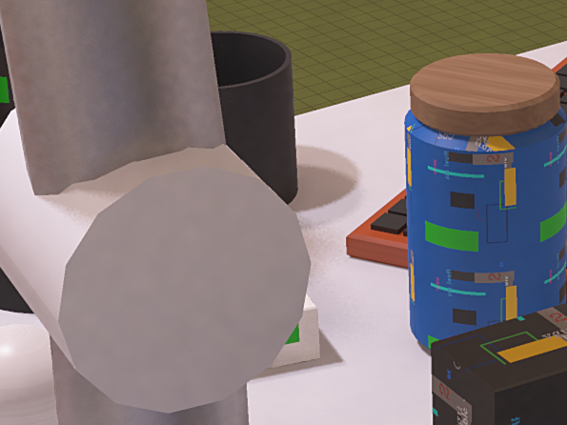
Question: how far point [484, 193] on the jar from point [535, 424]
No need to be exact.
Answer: 13 inches

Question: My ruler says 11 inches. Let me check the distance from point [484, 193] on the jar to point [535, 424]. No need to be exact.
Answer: 11 inches

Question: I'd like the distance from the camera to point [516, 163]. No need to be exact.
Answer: 40 inches

